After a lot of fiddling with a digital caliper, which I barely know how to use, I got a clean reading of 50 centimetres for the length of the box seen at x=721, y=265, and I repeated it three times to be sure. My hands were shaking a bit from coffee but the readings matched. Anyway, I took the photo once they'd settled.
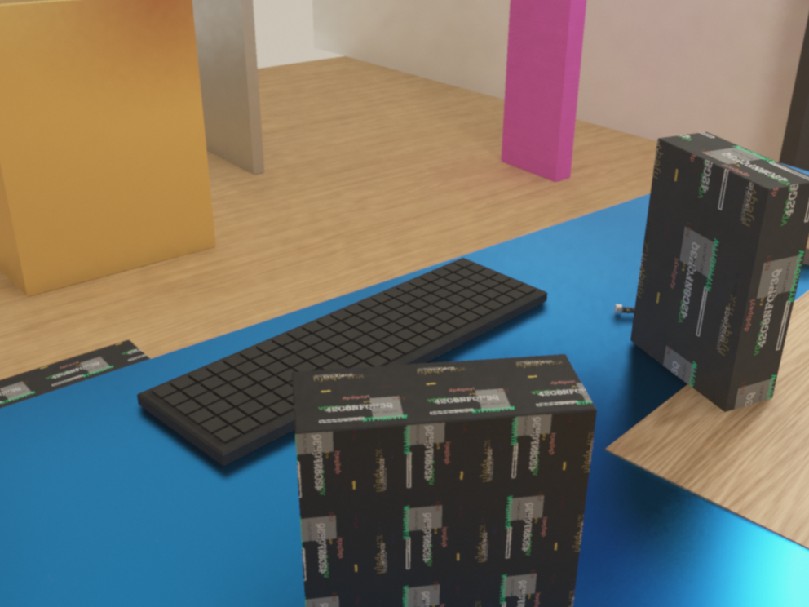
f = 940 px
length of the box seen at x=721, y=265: 50 centimetres.
